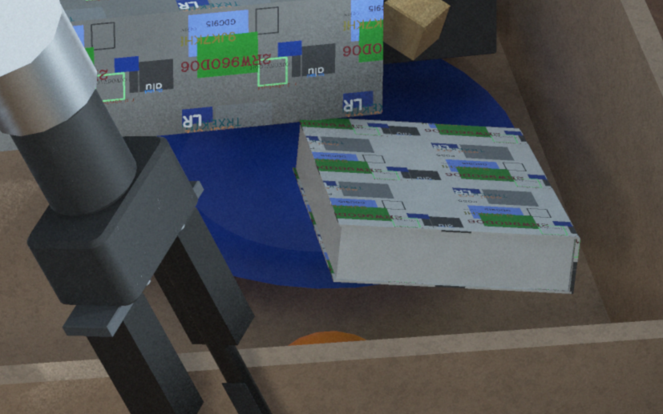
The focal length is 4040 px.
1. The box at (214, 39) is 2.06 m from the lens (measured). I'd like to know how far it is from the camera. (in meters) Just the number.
2.06
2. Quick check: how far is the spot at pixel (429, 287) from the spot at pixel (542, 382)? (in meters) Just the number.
0.29
